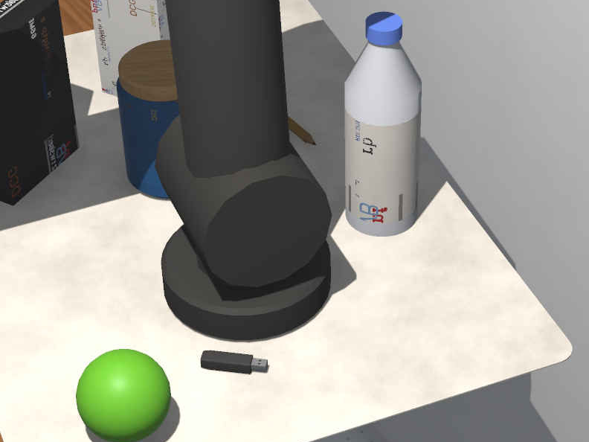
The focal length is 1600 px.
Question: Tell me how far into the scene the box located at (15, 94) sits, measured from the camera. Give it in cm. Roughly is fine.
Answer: Close to 139 cm.

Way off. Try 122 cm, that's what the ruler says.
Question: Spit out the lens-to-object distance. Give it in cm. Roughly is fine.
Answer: It's 122 cm.

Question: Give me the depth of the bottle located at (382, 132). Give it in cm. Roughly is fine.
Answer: The depth is 116 cm.

